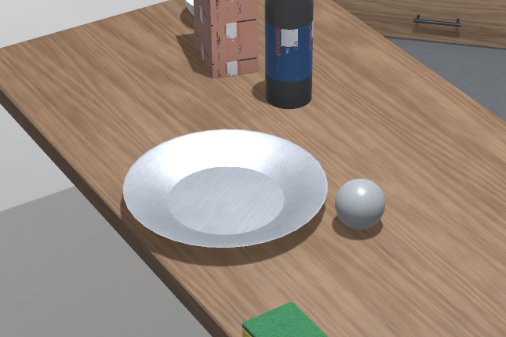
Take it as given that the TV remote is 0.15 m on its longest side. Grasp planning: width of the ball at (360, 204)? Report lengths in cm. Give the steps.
Depth ~ 152.7 cm
Opposite edges: (335, 204), (384, 204)
Apparent span = 384 - 335 = 49 px
Focal length ~ 1380 px
True span = depth * apparent span / focal length = 152.7 * 49 / 1380 = 5.4 cm
